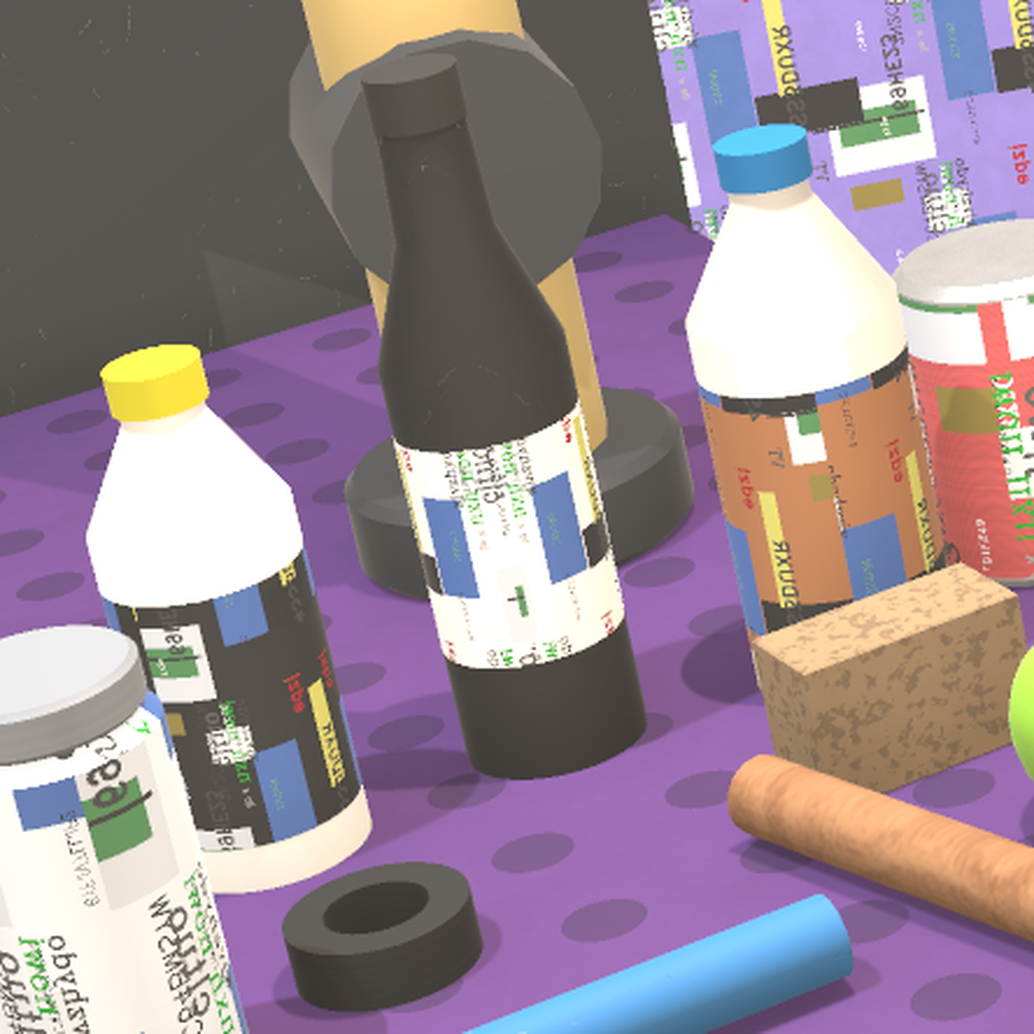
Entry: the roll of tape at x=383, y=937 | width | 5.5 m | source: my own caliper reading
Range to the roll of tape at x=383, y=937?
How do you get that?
5.5 m can't be right, so I'll go by the picture.
Actual size ≈ 5.5 cm
Opposite edges: (289, 960), (476, 913)
Size in the image = √((476 - 289)² + (960 - 913)²) = 193 px
Focal length ≈ 4120 px
Depth = focal length × actual size / size in the image = 4120 × 5.5 / 193 = 117.4 cm
